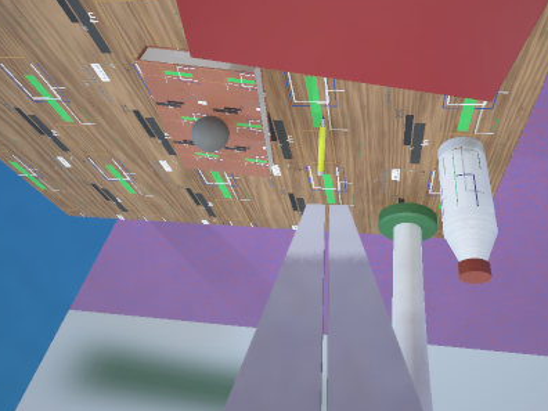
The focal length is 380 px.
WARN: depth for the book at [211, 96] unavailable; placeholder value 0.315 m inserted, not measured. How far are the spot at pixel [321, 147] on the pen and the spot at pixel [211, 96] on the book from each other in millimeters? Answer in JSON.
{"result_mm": 142}
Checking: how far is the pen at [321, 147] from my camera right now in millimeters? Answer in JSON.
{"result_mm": 455}
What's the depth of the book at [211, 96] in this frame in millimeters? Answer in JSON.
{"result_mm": 401}
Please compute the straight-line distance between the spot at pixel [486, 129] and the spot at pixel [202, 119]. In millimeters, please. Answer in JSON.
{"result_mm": 309}
